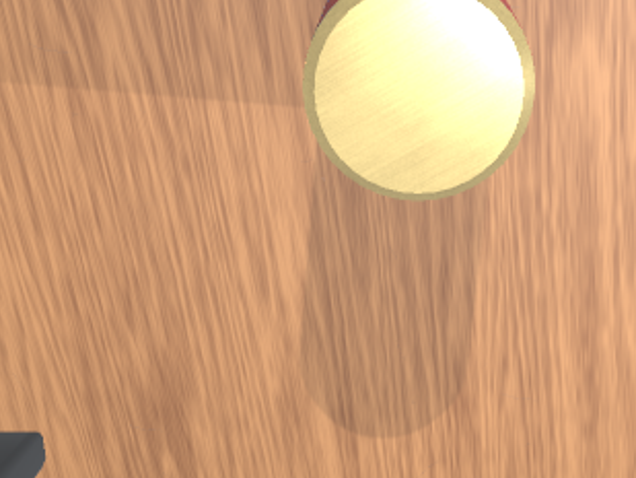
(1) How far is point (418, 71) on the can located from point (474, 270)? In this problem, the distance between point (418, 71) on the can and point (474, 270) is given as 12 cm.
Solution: 12 cm
